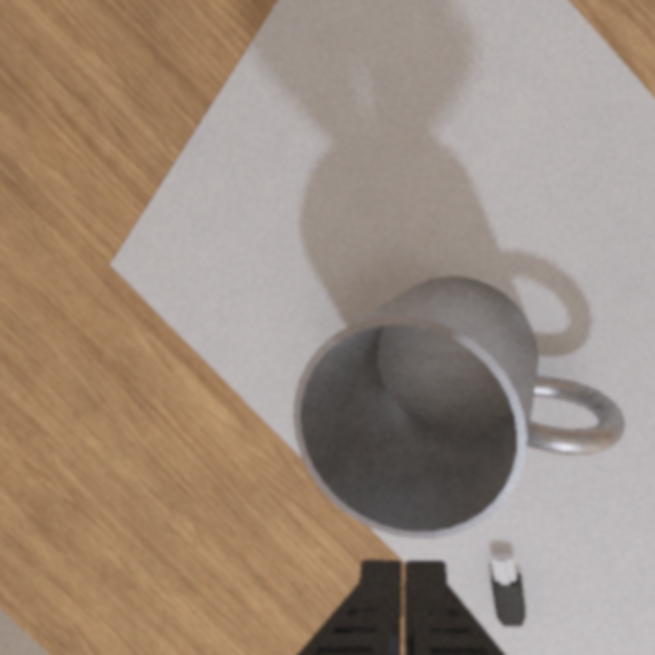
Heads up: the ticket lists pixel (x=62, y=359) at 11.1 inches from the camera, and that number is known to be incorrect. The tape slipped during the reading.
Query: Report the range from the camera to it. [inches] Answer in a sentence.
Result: It's about 15.3 inches away.
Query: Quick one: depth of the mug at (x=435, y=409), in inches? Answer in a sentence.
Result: The mug at (x=435, y=409) sits about 11.2 inches away.
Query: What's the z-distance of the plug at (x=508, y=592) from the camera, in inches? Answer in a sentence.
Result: It's about 11.1 inches away.
